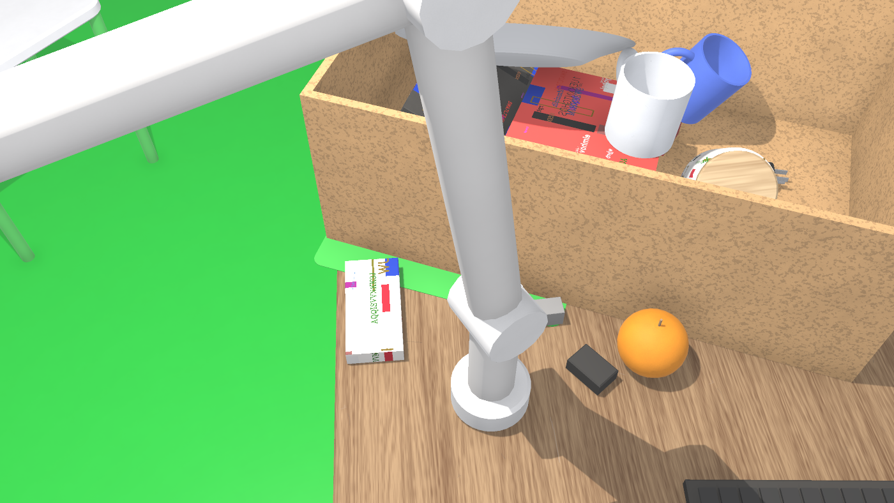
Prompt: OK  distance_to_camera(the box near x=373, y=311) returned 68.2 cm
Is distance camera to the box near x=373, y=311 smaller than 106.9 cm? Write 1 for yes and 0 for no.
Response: 1

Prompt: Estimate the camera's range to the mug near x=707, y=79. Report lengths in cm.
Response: 74.5

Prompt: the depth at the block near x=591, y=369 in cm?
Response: 64.7

